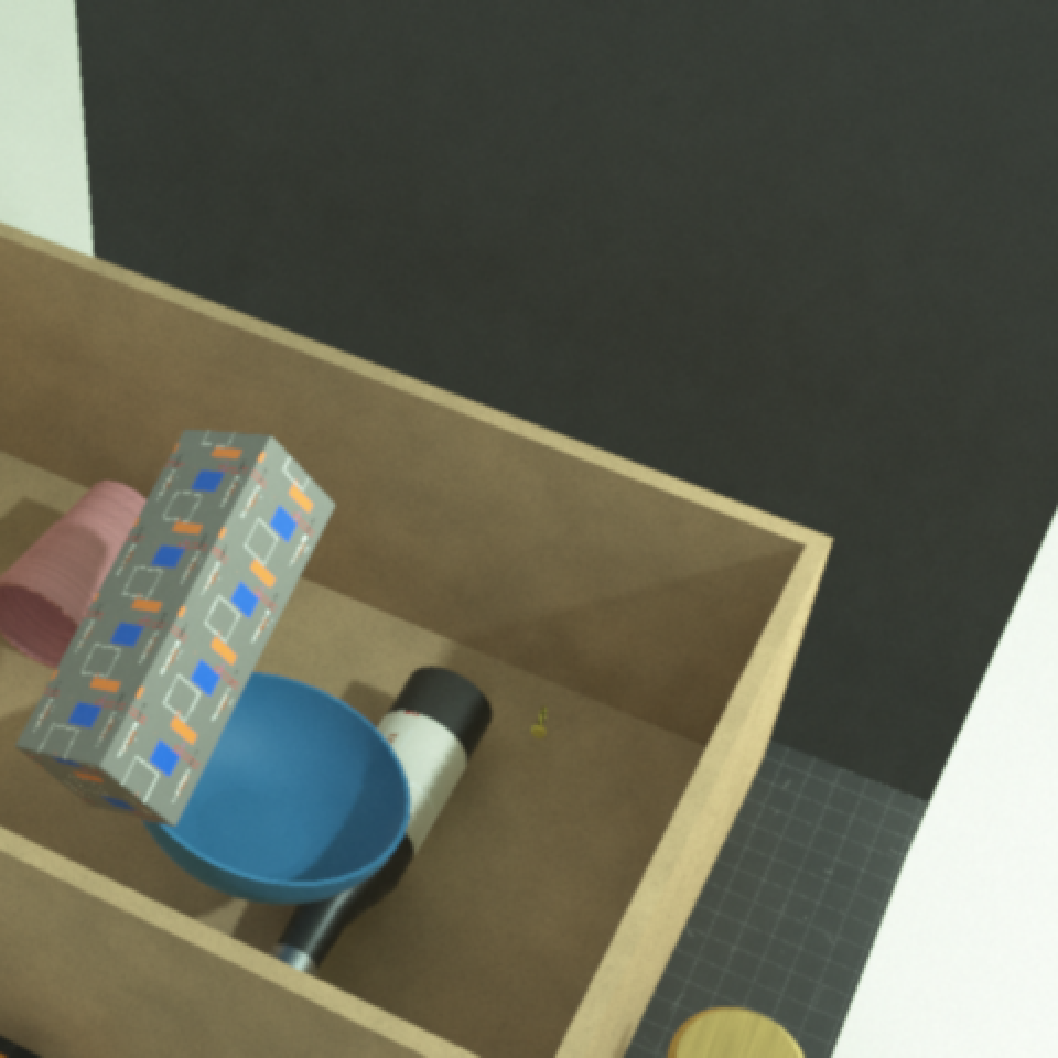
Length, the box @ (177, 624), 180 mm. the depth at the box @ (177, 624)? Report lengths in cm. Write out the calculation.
Real size = 18.0 cm, as given
Edge pixels: (87, 801), (269, 436)
Size in the image = √((269 - 87)² + (801 - 436)²) = 408 px
Focal length ≈ 2160 px
Depth = focal length · real size / size in the image = 2160 · 18.0 / 408 = 95.3 cm
